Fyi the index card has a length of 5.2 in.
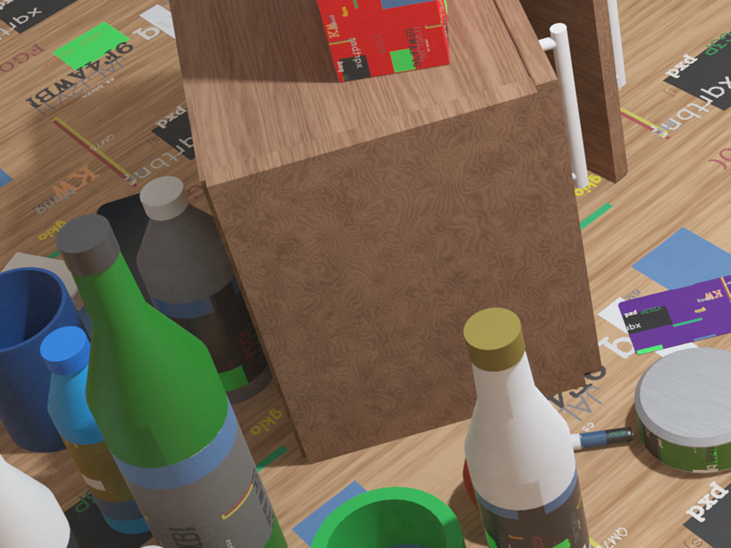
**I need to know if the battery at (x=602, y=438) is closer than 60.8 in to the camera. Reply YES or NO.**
YES

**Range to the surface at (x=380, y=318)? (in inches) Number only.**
38.7

